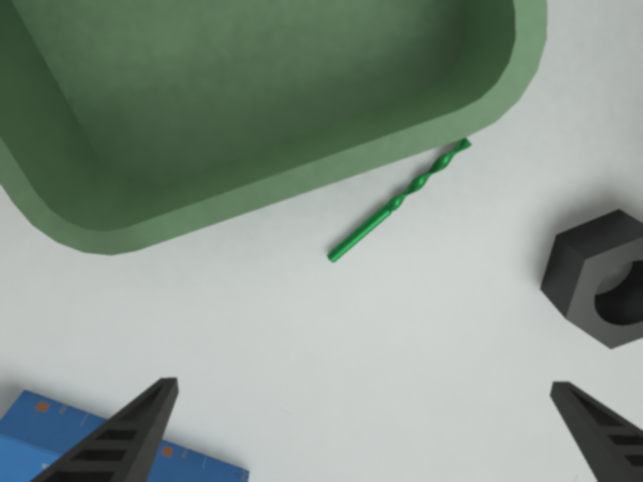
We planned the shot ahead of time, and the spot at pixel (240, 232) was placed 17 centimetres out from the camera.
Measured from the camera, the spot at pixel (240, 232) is 17 centimetres away.
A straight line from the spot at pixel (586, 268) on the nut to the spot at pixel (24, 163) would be 16.5 centimetres long.
